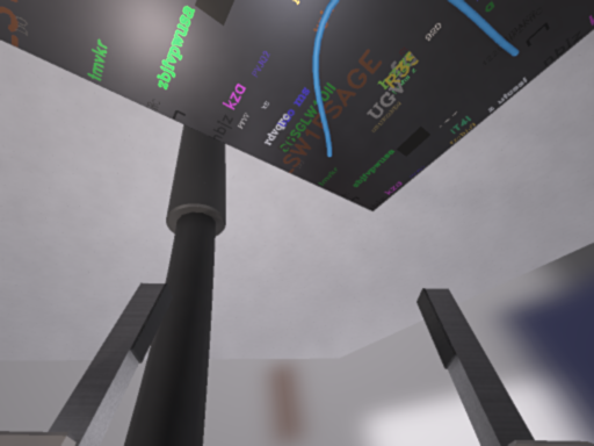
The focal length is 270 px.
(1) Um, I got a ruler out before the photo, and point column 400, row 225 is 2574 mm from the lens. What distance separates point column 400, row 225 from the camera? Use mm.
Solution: Along the camera's viewing axis, point column 400, row 225 is 2574 mm out.
